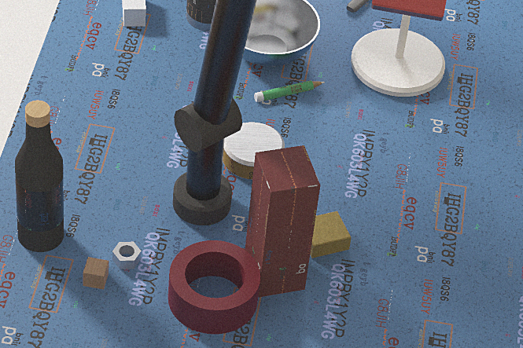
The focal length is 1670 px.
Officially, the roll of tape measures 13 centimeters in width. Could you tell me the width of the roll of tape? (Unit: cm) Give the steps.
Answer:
Real size = 13.0 cm (as stated)
No estimate is needed, so the answer is 13.0 cm.
